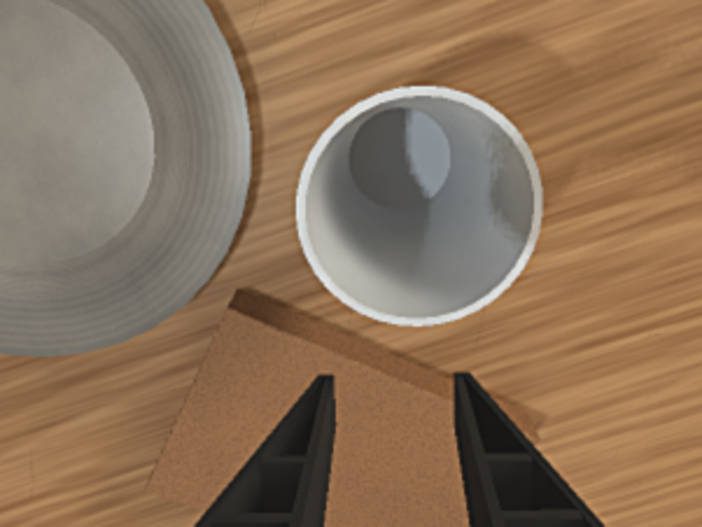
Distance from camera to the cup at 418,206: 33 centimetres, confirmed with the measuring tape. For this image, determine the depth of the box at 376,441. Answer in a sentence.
The range from the camera to the box at 376,441 is 35.5 centimetres.
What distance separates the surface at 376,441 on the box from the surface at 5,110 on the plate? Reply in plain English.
Straight-line distance, the surface at 376,441 on the box to the surface at 5,110 on the plate: 27.4 centimetres.
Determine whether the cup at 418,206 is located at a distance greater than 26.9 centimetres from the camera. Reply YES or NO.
YES
